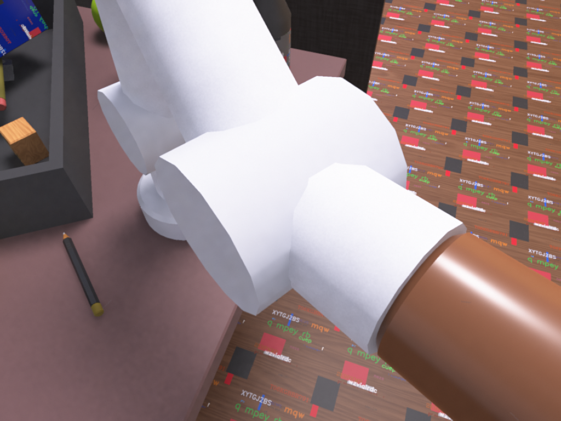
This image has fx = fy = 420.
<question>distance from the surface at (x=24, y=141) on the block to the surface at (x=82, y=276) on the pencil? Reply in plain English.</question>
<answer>Just about 17.6cm.</answer>
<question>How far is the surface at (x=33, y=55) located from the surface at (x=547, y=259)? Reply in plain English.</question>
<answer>My estimate is 123.6cm.</answer>
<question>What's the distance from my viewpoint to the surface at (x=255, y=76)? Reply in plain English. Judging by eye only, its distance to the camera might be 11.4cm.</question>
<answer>Depth: 16.1cm.</answer>
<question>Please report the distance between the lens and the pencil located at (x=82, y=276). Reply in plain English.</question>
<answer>Close to 38cm.</answer>
